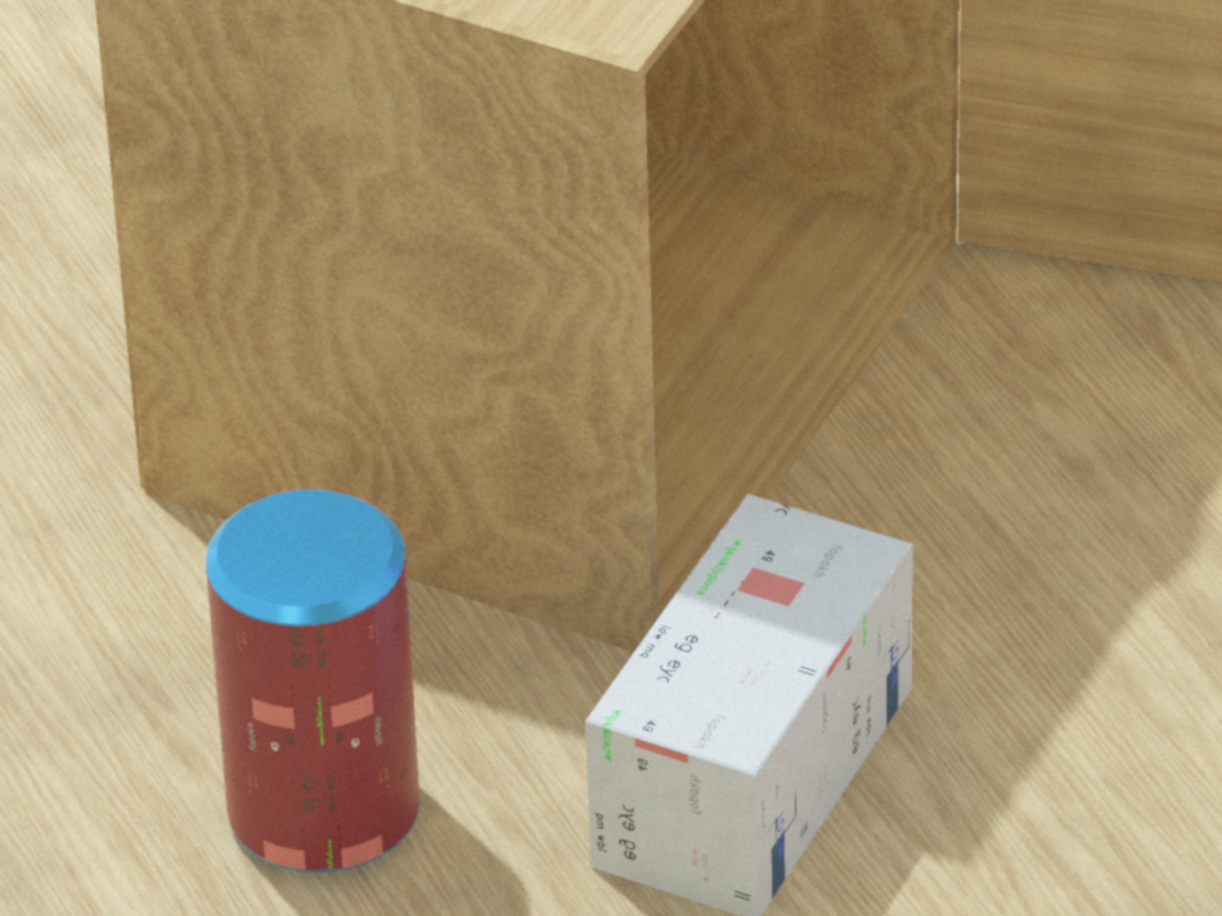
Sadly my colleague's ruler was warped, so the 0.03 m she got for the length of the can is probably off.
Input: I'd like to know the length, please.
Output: My estimate is 0.13 m.
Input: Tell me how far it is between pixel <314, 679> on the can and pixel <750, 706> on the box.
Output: Close to 0.15 m.
